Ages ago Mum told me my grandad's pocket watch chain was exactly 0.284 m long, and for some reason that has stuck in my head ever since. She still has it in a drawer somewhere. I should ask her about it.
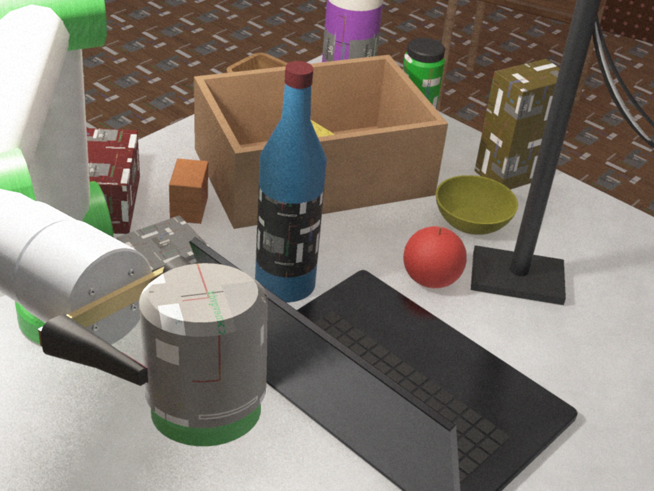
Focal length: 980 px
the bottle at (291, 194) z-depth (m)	1.105
